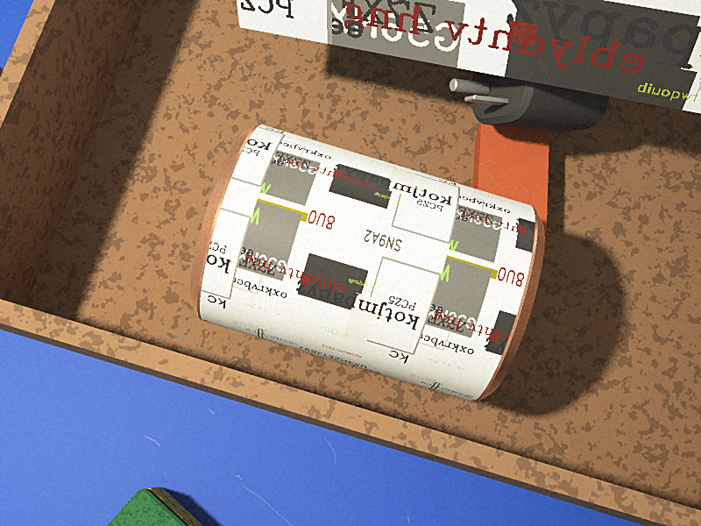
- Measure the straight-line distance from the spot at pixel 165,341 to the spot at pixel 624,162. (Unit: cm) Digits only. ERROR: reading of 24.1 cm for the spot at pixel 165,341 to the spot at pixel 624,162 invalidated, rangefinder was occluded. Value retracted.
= 21.3
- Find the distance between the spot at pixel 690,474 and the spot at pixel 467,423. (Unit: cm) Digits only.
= 9
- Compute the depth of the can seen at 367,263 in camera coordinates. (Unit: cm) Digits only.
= 25.6
